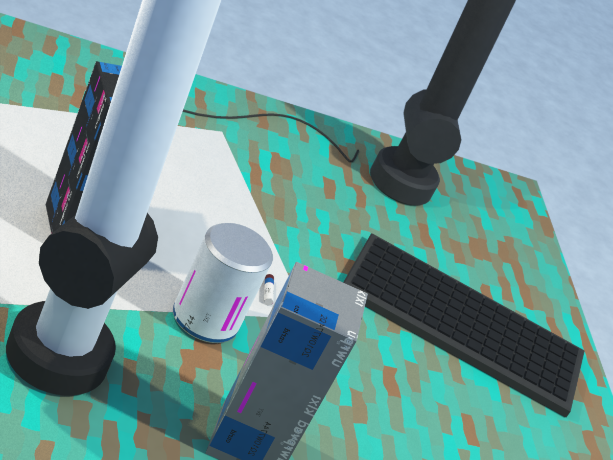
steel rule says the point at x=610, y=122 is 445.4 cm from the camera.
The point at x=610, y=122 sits 445.4 cm from the camera.
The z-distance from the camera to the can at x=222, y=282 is 129.6 cm.
